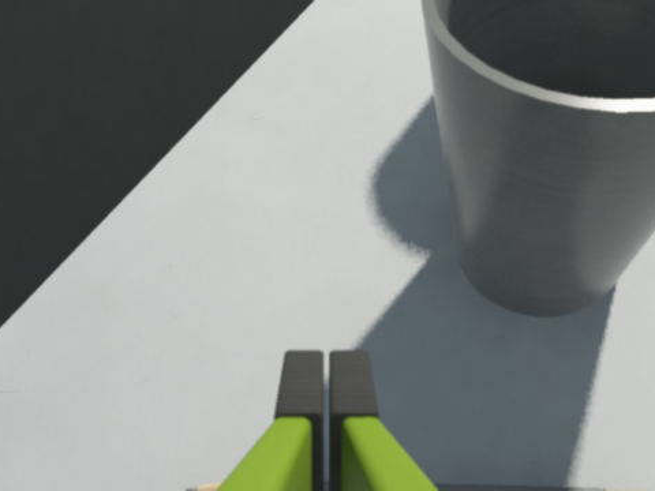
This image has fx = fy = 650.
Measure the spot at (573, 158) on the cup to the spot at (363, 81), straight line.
About 17.4 cm

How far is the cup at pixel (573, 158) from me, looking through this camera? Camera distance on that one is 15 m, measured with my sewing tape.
15 m can't be right. It looks like about 14.6 cm.

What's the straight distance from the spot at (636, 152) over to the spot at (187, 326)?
About 16.5 cm

